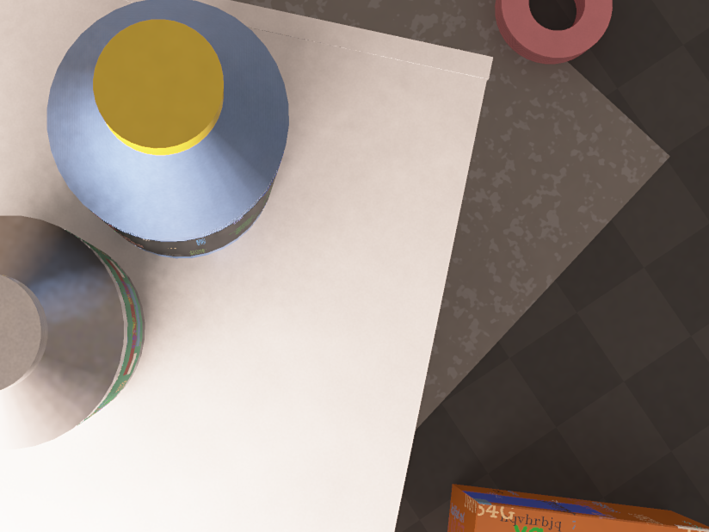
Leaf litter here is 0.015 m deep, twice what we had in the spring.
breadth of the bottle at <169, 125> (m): 0.06
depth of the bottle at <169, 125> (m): 0.31
